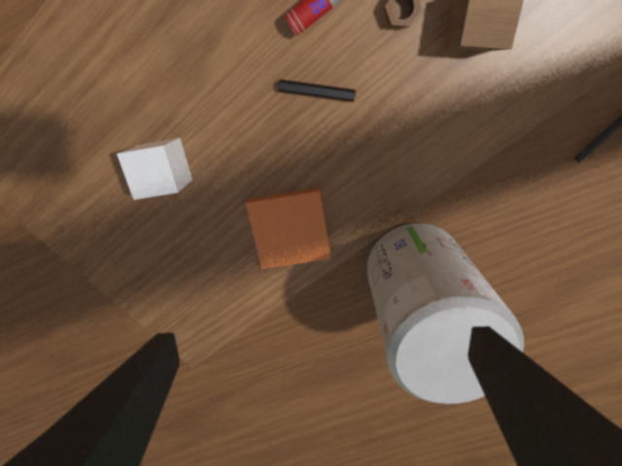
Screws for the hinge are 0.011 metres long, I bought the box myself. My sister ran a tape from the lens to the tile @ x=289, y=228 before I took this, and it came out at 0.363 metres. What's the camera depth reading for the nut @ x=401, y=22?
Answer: Roughly 0.292 metres
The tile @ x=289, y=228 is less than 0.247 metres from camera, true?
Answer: No
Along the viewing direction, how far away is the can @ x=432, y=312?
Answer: Roughly 0.247 metres
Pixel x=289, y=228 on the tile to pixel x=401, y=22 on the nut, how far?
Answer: Roughly 0.193 metres
